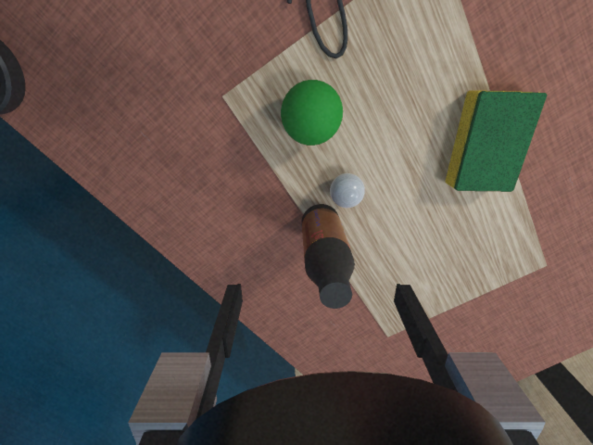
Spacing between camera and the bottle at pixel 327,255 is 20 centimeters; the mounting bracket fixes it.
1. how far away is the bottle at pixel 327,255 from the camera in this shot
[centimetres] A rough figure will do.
20
